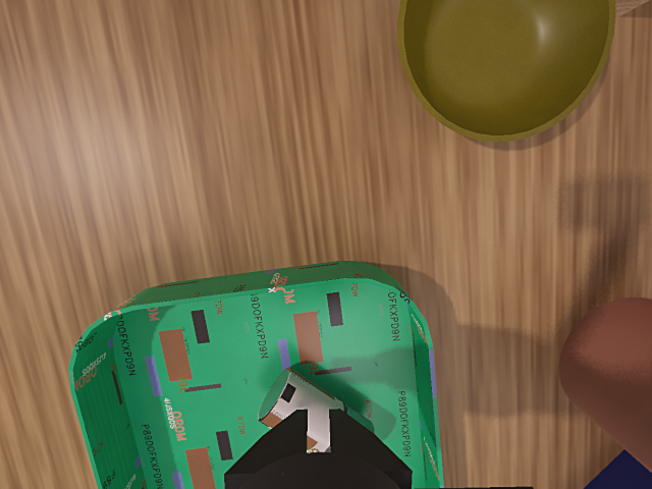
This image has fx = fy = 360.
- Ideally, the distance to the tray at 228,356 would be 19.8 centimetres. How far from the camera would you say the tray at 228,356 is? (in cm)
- 22 centimetres
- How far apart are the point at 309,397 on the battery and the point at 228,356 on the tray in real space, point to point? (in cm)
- 5.7 centimetres
